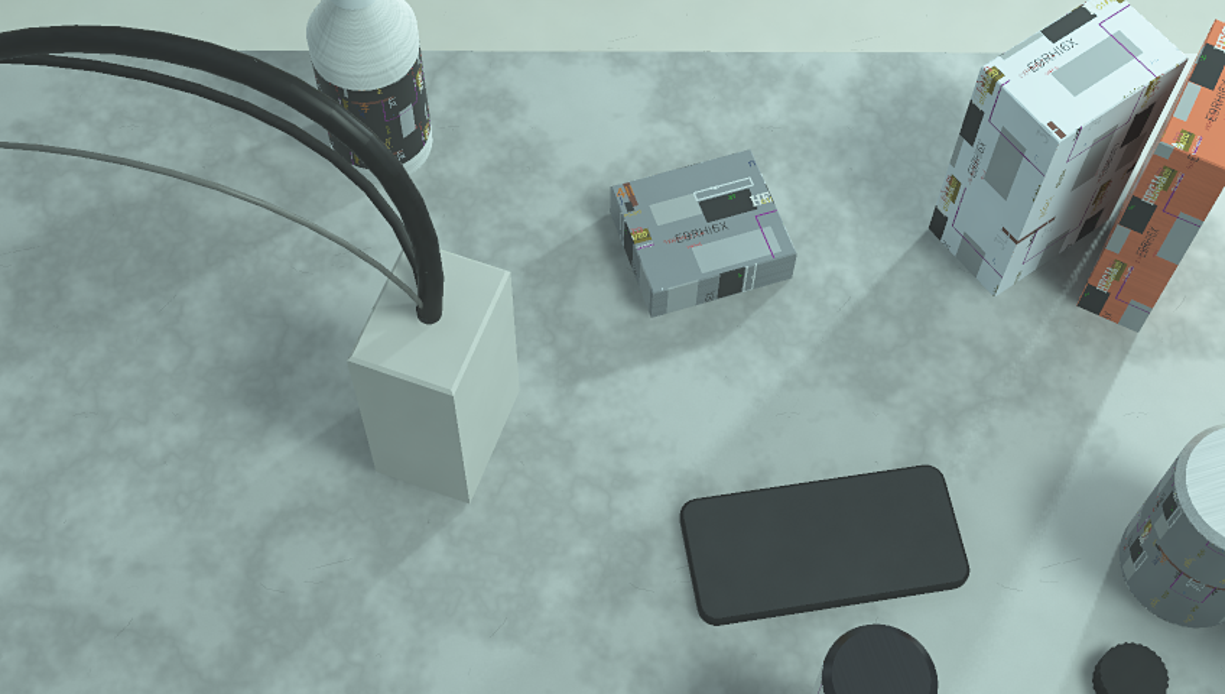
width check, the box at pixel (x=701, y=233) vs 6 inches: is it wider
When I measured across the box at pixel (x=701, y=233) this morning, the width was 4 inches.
no
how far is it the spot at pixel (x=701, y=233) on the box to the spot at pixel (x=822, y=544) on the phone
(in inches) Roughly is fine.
9 inches
